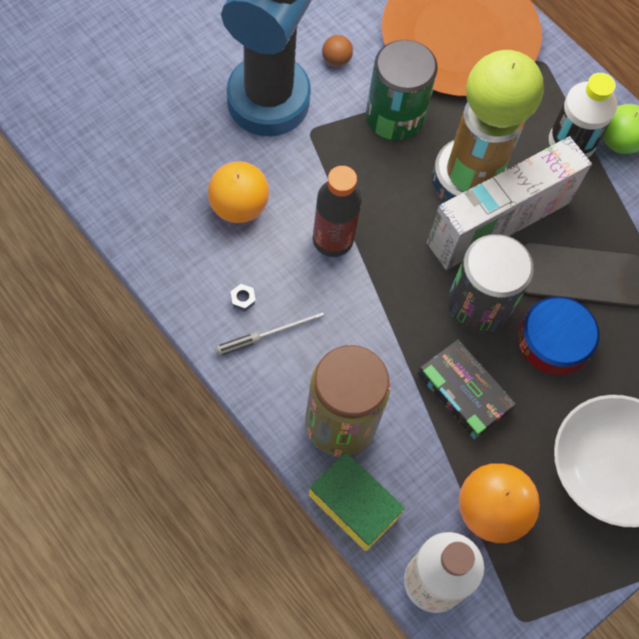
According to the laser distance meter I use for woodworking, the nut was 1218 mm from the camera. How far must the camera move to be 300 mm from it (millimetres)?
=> 918 mm
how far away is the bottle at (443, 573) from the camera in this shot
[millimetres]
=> 992 mm
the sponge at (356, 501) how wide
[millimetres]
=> 86 mm
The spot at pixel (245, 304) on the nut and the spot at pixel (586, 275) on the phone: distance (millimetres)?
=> 400 mm
